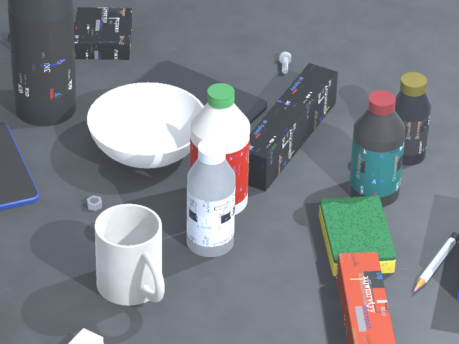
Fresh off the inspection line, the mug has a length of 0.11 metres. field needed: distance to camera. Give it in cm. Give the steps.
True size ≈ 11.0 cm (from the question)
Opposite edges: (127, 204), (131, 305)
Size in pixels = √((131 − 127)² + (305 − 204)²) = 101 px
Focal length ≈ 1890 px
Depth = focal length × true size / size in pixels = 1890 × 11.0 / 101 = 205.8 cm
